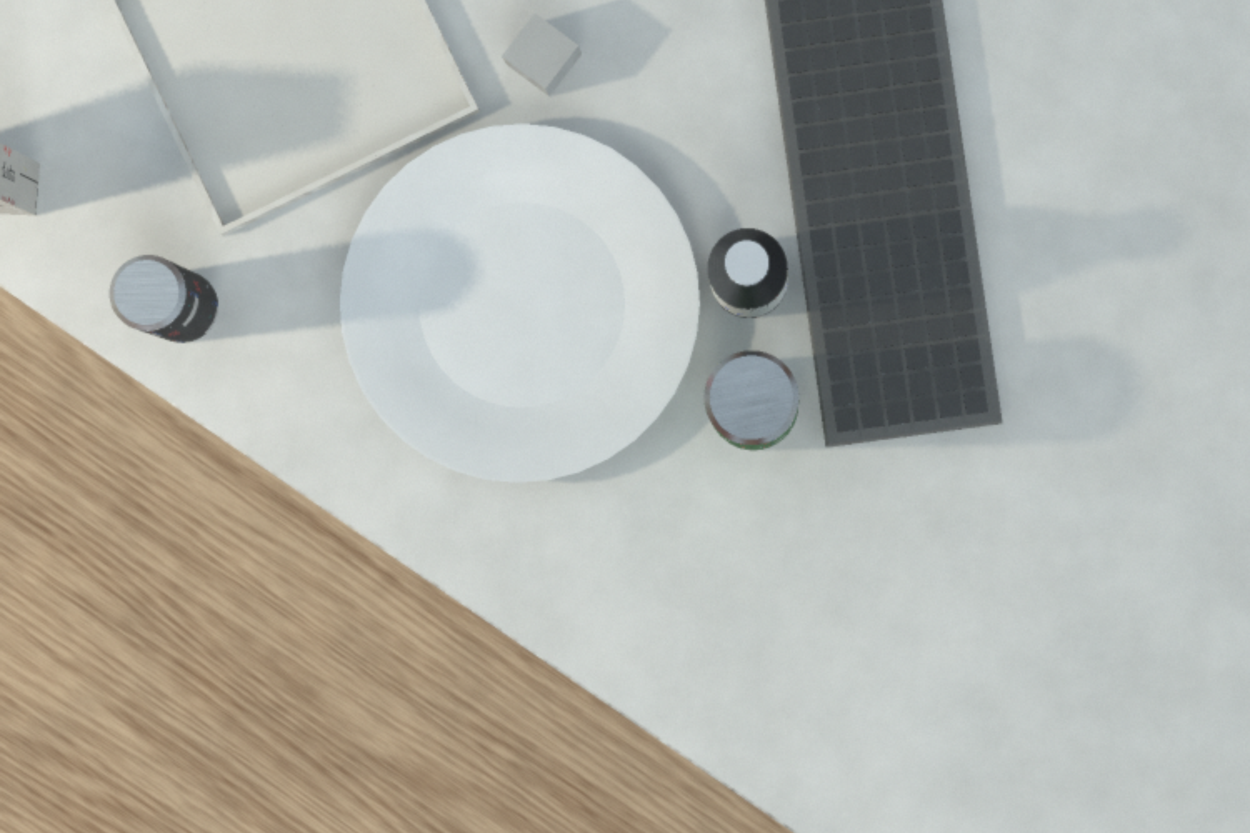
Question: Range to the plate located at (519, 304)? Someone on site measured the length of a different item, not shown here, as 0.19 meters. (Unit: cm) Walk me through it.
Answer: Actual span ≈ 25.9 cm
Edge pixels: (393, 429), (645, 177)
Apparent span = √((645 − 393)² + (429 − 177)²) = 356 px
Focal length ≈ 3140 px
Distance from the camera = focal length × actual span / apparent span = 3140 × 25.9 / 356 = 228.4 cm
